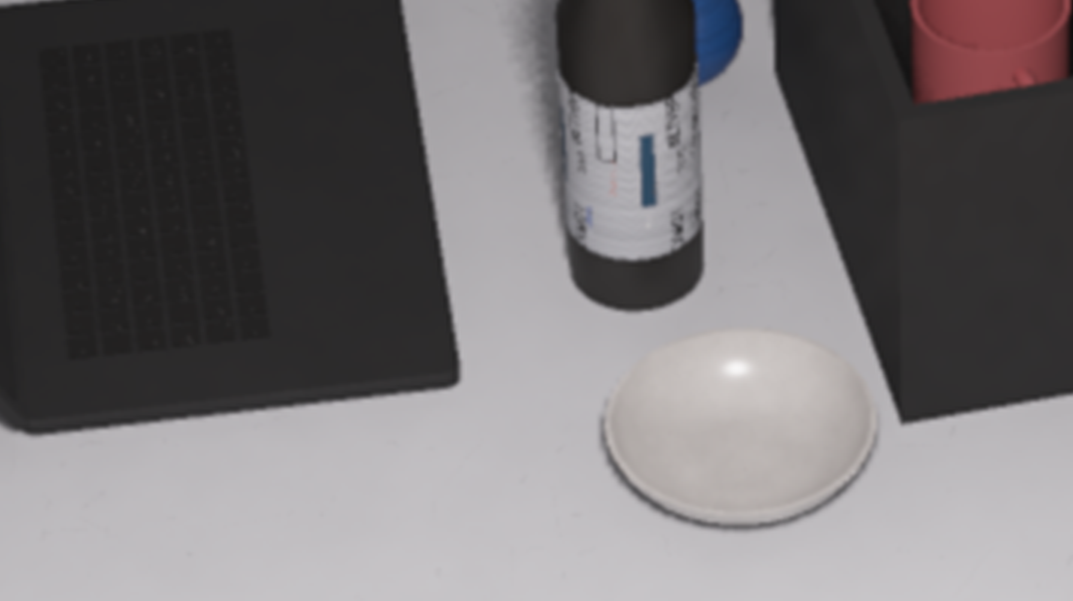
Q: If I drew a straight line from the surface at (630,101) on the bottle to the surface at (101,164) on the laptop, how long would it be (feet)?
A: 1.2 ft
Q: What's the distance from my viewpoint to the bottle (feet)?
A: 11.5 ft
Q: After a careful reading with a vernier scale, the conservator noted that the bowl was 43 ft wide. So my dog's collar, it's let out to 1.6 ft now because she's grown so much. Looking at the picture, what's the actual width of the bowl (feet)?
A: Roughly 0.5 ft. The 43 ft figure must have the wrong number or unit.
